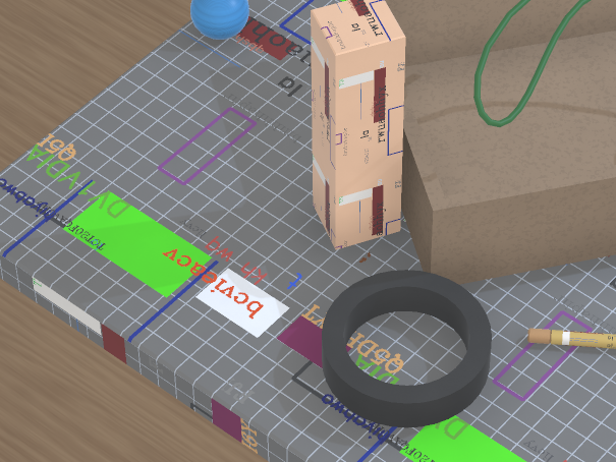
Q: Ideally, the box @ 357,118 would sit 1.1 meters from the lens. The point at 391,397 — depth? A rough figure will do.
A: Maybe 1.5 meters.
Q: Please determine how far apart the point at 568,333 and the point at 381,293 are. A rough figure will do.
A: Straight line: 0.1 meters.
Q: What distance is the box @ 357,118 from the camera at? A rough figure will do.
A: Around 1.5 meters.
